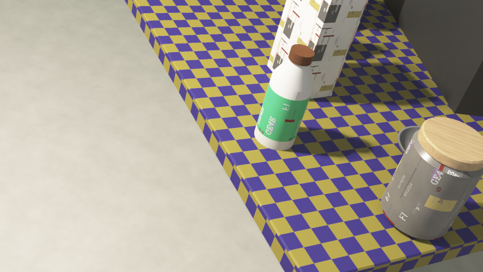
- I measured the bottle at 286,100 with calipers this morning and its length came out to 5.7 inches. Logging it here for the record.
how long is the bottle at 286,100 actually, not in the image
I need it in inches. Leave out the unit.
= 5.7
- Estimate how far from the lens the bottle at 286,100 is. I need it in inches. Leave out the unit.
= 30.8
